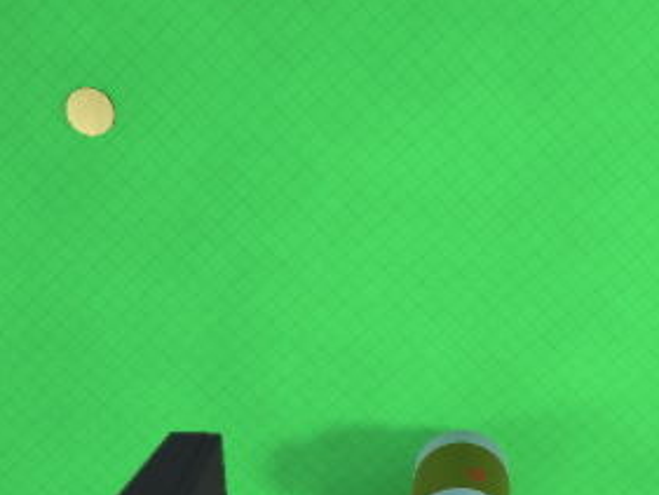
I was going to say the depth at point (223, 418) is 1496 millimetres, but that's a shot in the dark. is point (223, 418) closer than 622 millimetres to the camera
yep
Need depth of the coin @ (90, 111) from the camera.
500 millimetres
